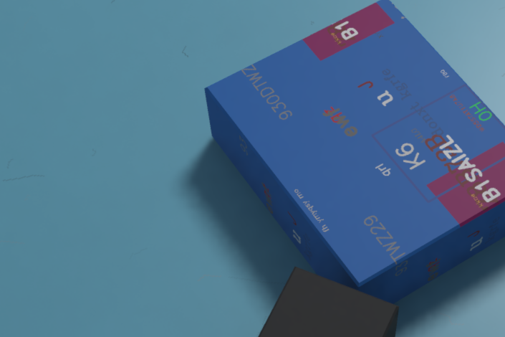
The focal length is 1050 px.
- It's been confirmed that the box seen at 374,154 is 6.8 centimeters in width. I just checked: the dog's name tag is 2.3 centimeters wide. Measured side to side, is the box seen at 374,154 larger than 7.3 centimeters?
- No.
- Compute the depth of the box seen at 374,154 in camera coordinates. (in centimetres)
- 29.4 centimeters.
